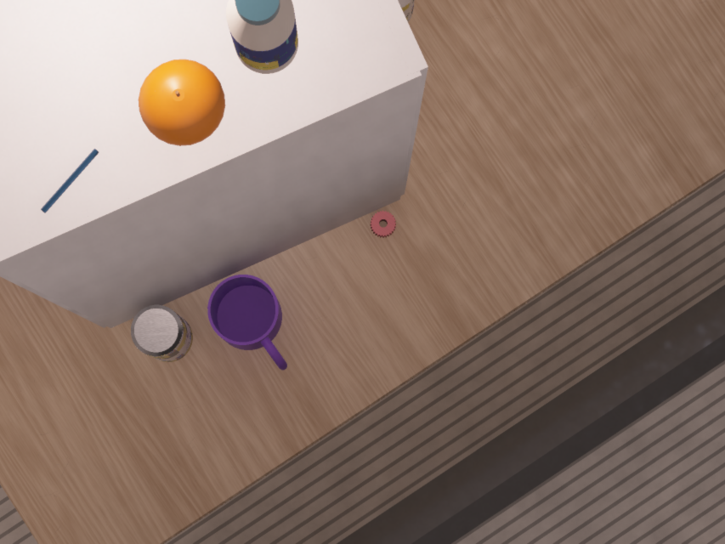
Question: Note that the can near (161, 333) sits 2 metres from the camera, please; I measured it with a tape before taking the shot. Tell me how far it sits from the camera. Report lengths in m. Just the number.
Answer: 2

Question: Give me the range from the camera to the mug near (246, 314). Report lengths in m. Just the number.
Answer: 2.14

